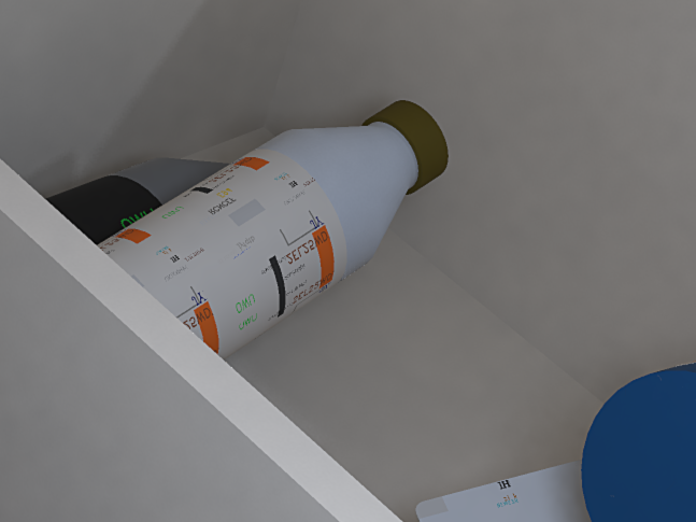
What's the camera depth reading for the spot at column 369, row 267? 799 millimeters.
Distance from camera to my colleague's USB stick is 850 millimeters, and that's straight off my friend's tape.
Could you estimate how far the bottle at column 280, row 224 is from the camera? 648 millimeters.
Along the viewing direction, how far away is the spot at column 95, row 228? 676 millimeters.
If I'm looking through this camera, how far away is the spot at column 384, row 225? 680 millimeters.
